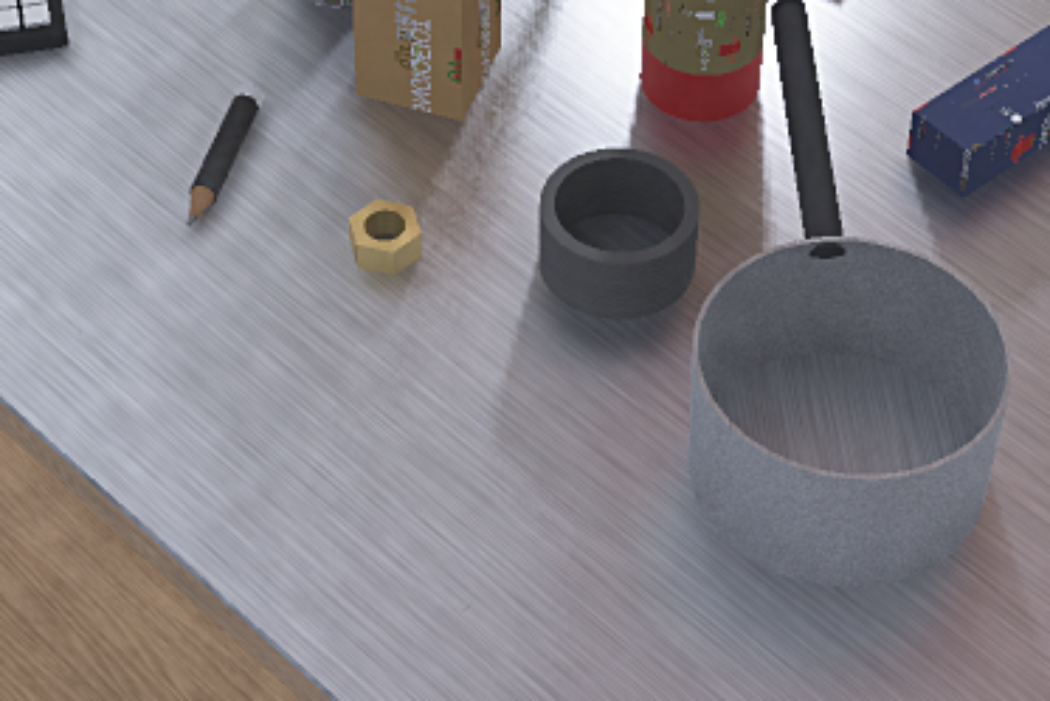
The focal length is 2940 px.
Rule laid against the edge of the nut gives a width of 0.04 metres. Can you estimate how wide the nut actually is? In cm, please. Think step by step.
Real span ~ 4.0 cm, as given
So the width is 4.0 cm.
